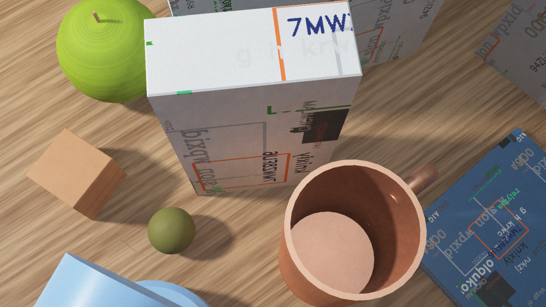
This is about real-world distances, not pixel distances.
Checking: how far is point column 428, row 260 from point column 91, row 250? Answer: 23.2 cm
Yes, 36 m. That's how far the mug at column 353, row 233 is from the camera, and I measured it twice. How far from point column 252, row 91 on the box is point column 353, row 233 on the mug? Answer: 17.4 cm
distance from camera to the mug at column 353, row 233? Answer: That 36 m doesn't fit this picture. I'd estimate 35.6 cm.
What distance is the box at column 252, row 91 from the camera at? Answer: 21.6 cm
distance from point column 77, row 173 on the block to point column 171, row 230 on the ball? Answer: 7.2 cm
